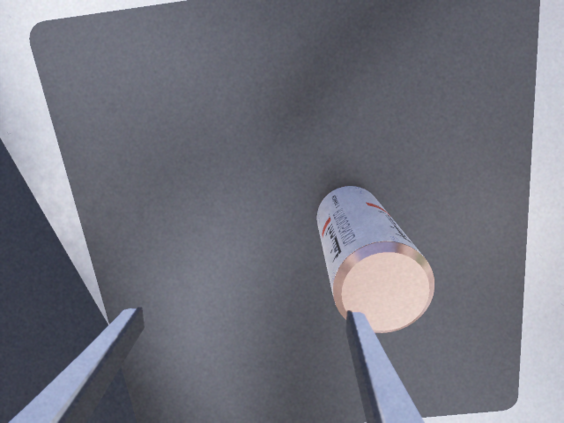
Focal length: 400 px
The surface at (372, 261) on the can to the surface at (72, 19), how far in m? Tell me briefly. 0.277 m
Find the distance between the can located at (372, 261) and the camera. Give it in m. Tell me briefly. 0.199 m from the camera.
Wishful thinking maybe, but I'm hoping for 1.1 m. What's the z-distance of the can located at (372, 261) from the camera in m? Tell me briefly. Estimated at 0.199 m.
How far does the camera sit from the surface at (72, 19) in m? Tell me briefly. It's about 0.292 m away.
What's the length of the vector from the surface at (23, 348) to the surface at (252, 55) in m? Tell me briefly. Around 0.566 m.
